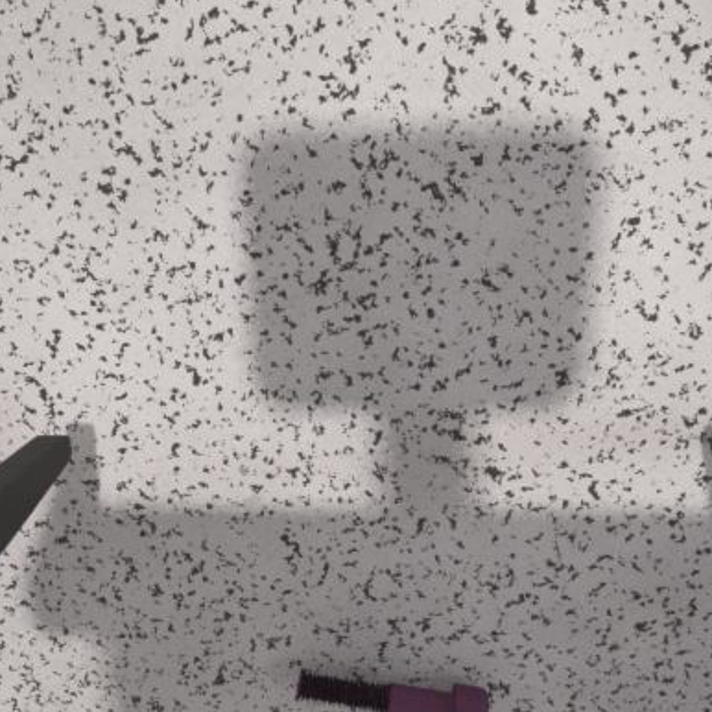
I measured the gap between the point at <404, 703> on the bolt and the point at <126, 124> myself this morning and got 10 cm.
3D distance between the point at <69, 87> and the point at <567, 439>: 9 cm
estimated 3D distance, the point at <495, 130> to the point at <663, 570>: 7 cm
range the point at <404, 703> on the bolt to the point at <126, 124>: 10 cm
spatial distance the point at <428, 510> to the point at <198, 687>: 6 cm
